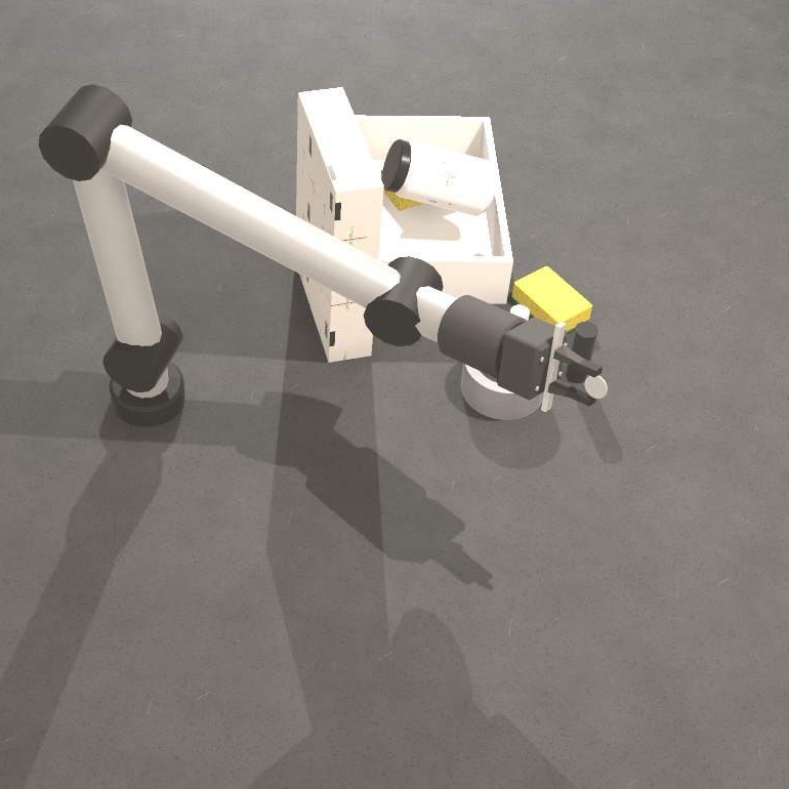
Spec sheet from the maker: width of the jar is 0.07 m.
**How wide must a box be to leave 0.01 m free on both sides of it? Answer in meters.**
0.09

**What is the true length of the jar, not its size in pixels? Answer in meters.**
0.14

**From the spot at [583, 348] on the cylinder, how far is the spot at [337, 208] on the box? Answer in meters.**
0.35

